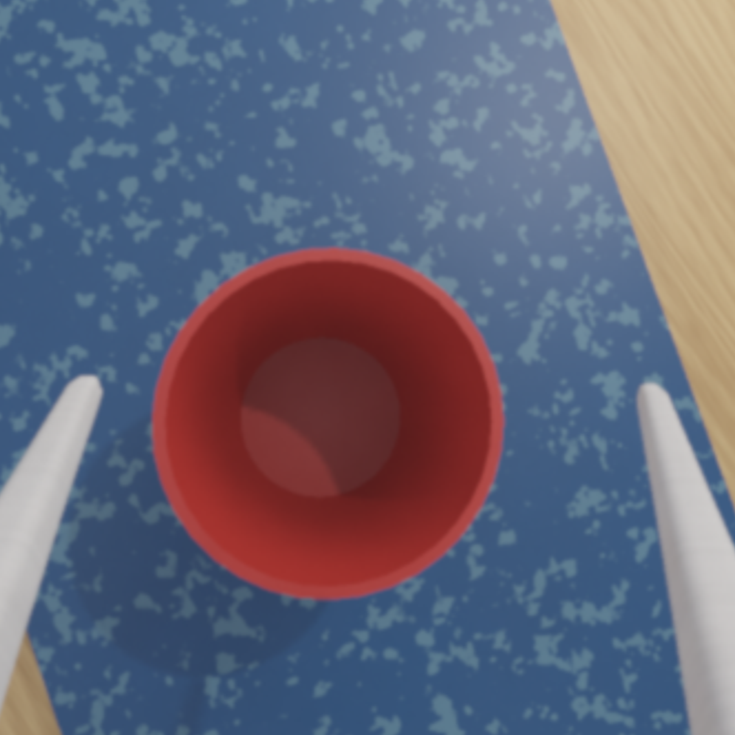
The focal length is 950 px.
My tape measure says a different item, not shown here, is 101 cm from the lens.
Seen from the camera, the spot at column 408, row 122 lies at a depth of 34.4 cm.
